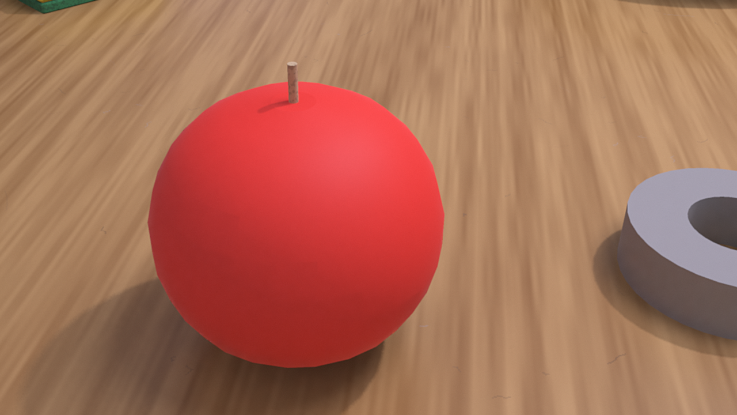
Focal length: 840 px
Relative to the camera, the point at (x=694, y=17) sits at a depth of 0.476m.
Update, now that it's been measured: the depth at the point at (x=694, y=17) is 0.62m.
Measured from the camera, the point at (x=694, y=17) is 0.62m away.
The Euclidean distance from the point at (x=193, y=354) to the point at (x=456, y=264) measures 0.118m.
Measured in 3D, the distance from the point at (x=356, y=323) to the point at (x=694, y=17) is 0.464m.
